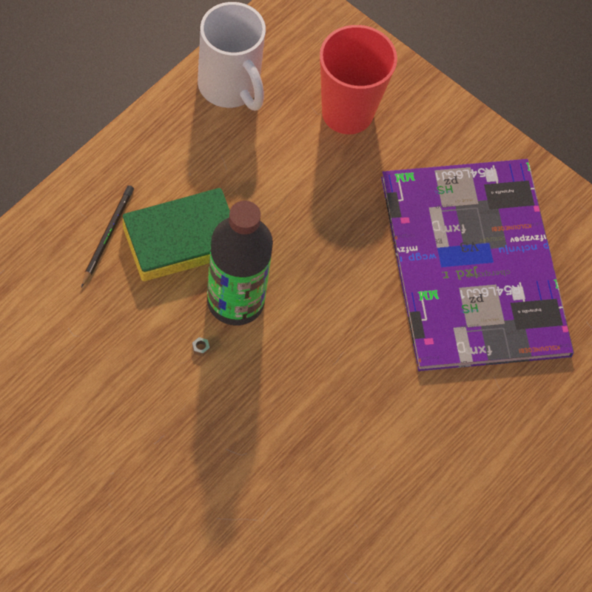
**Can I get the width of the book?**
about 0.16m

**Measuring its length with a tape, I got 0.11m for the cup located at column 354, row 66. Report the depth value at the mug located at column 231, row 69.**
about 1.76m

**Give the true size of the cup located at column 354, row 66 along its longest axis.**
0.11m

